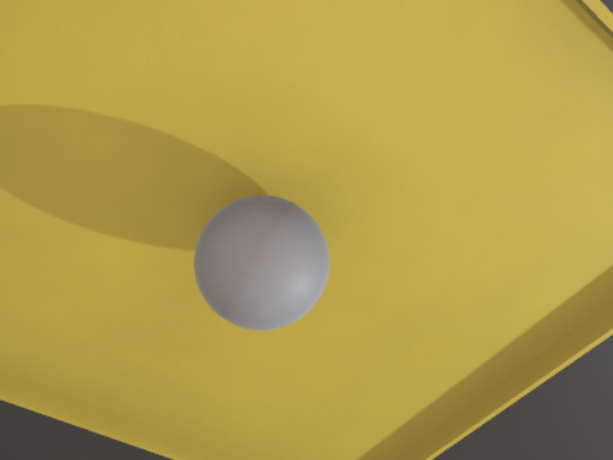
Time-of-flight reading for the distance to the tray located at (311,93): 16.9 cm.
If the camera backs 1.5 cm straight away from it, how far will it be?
18.4 cm

